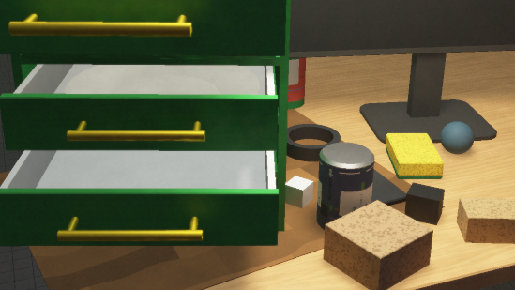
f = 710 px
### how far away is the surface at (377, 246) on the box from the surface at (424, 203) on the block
Roughly 16.4 cm.

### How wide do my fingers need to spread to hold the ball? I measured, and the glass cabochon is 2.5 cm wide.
Roughly 5.5 cm.

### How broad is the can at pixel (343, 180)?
Roughly 7.2 cm.

